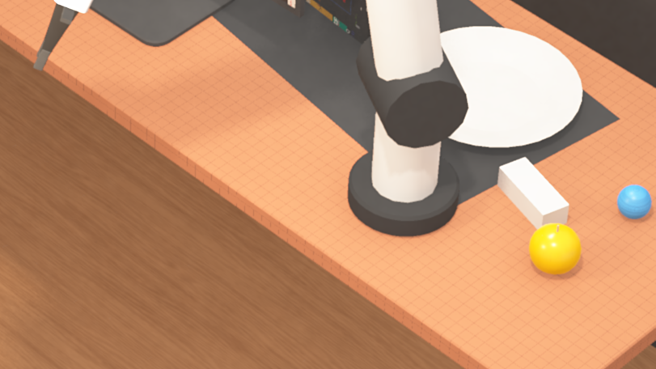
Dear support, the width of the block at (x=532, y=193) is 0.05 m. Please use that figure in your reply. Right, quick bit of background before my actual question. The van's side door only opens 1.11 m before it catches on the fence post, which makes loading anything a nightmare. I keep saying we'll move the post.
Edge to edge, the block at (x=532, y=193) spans 0.05 m.
